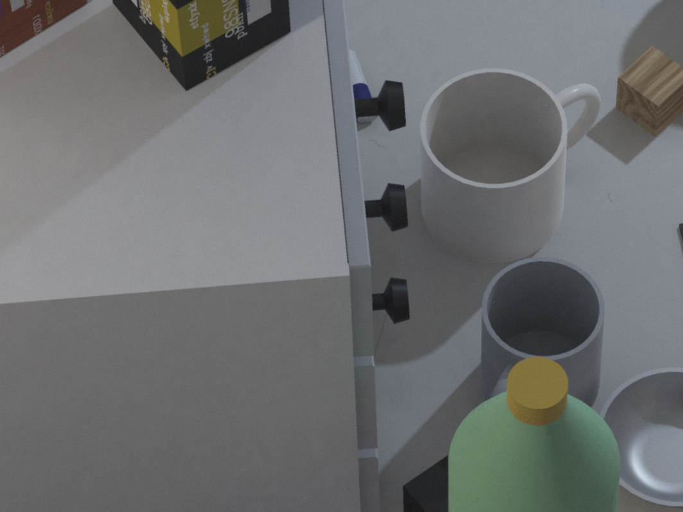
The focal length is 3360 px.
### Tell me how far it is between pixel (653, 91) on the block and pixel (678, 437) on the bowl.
Around 0.23m

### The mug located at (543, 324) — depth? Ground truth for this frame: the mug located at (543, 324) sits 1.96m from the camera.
1.96m

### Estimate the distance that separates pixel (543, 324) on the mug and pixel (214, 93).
Around 0.33m

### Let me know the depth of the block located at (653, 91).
Around 2.02m

